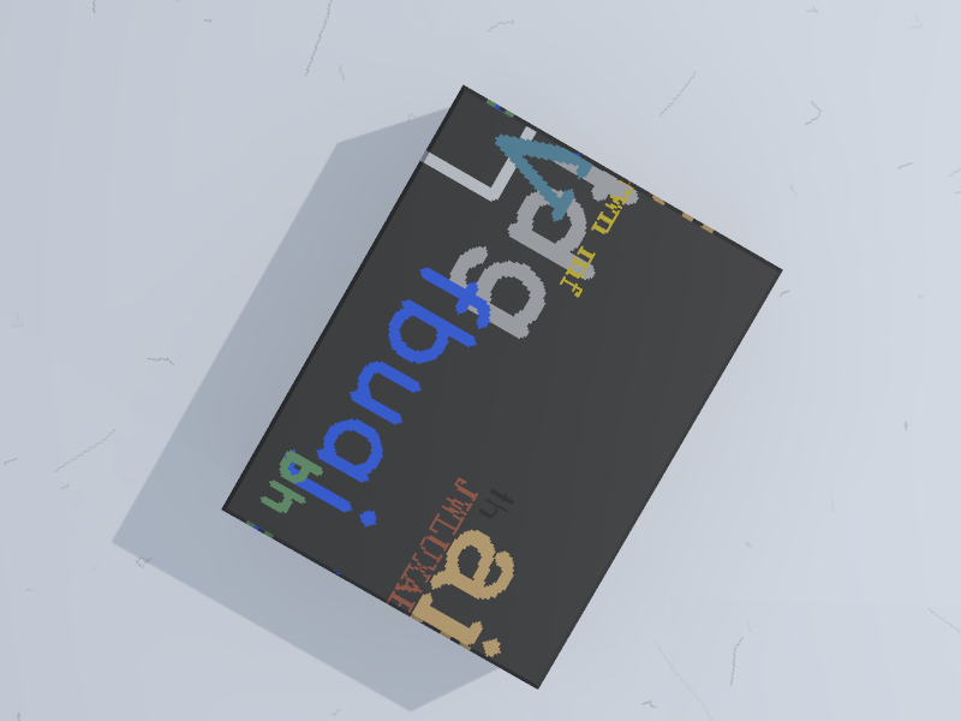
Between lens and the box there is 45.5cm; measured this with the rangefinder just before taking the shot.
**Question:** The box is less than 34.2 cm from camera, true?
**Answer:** Nope

